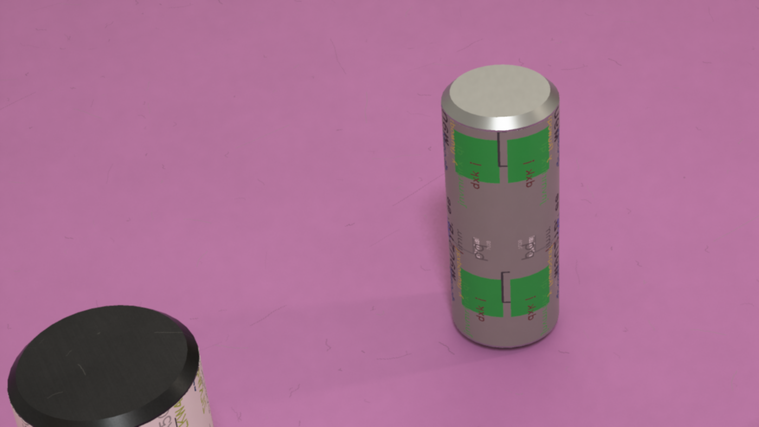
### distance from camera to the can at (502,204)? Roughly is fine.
Relative to the camera, the can at (502,204) sits at a depth of 26 in.

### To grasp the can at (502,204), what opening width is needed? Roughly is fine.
For the can at (502,204), the width is 2 in.

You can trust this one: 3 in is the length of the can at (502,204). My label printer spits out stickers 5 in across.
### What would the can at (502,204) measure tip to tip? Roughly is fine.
The span of the can at (502,204) along its longest direction is 3 in.

